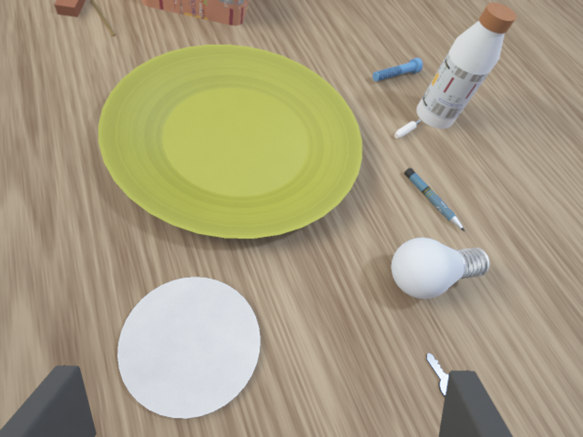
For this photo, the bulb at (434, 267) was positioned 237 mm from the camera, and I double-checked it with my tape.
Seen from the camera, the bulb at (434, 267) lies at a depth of 237 mm.
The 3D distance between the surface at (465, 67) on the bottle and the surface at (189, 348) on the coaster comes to 295 mm.
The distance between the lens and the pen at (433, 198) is 309 mm.
